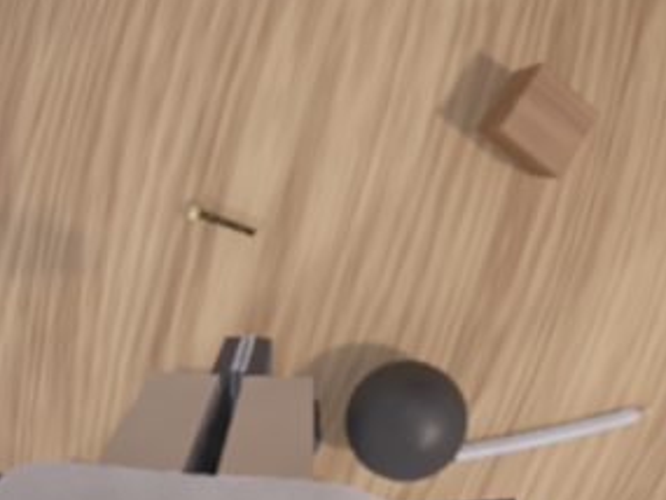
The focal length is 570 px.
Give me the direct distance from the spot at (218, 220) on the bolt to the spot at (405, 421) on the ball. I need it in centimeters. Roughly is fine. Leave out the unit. 12
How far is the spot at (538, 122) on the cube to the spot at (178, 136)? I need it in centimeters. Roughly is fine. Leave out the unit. 16
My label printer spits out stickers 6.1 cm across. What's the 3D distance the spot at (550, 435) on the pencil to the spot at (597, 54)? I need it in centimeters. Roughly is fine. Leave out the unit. 20
